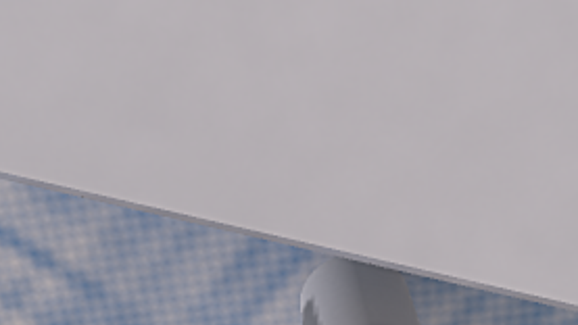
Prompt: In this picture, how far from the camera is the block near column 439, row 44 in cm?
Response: Roughly 6.7 centimetres.

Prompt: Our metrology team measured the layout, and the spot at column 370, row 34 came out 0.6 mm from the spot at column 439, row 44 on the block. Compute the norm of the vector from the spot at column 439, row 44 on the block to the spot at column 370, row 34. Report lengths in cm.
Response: 0.6 mm can't be right. It looks like about 0.6 centimetres.

